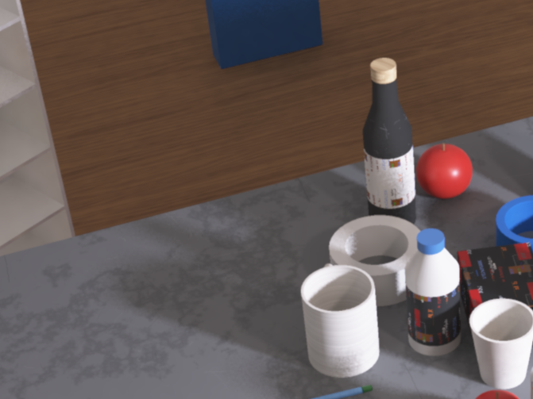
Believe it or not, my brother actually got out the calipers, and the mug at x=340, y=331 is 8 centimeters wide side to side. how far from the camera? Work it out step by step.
Real size ≈ 8.0 cm (given)
Opposite edges: (305, 322), (376, 317)
Size in the image = √((376 - 305)² + (322 - 317)²) = 71 px
Focal length ≈ 1440 px
Depth = focal length × real size / size in the image = 1440 × 8.0 / 71 = 162.3 cm
